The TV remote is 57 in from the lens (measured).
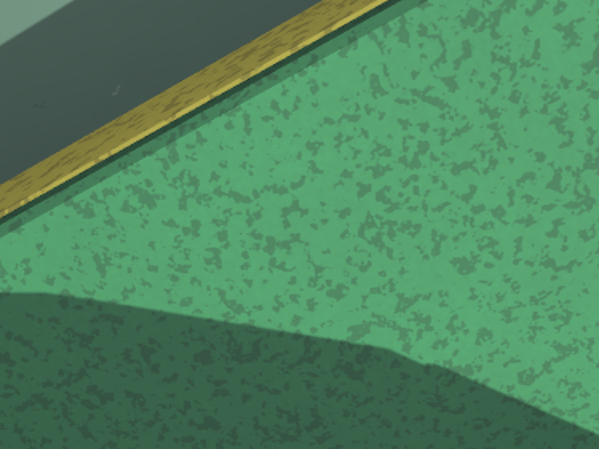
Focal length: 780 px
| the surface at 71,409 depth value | 3.5 in |
